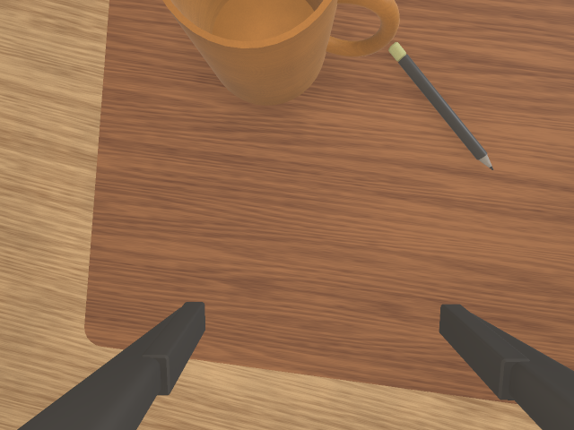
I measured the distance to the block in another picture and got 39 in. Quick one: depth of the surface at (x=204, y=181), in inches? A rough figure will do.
10 in.
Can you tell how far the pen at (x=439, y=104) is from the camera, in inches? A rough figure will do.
10 in.
